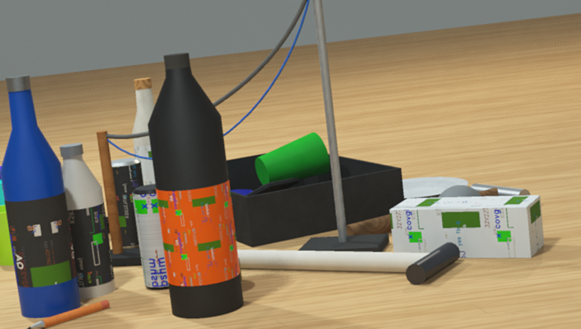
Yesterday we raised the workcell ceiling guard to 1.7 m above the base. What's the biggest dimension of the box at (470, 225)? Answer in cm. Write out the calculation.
Depth ≈ 166.8 cm
Edges: (391, 229), (542, 226)
Span in pixels = √((542 − 391)² + (229 − 226)²) = 151 px
Focal length ≈ 1270 px
Actual span = depth × span in pixels / focal length = 166.8 × 151 / 1270 = 19.8 cm
